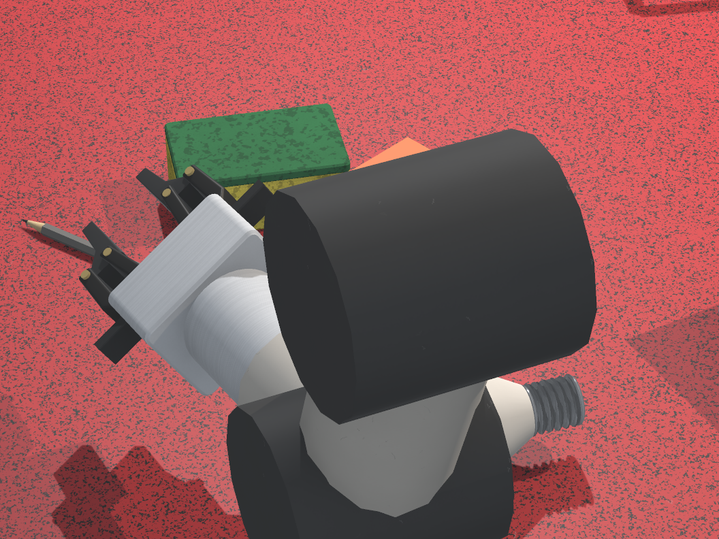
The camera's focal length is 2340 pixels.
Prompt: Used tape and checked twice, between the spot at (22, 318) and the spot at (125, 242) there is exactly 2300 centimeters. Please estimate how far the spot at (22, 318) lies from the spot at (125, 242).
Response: I think there's been a mix-up: it looks like 8.1 centimeters, not 2300 centimeters.

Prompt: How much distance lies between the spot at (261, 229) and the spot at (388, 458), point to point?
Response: roughly 47.9 centimeters

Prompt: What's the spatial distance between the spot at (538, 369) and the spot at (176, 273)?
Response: Looks like 21.9 centimeters.

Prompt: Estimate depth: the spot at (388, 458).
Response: About 81 centimeters.

